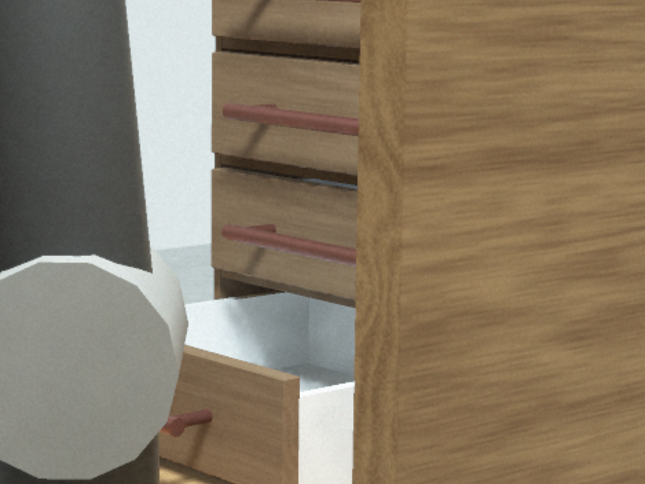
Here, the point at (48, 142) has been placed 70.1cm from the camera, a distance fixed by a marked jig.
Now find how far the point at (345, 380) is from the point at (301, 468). 24.7cm
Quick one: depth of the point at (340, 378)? 120.9cm
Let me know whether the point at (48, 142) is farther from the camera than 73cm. No
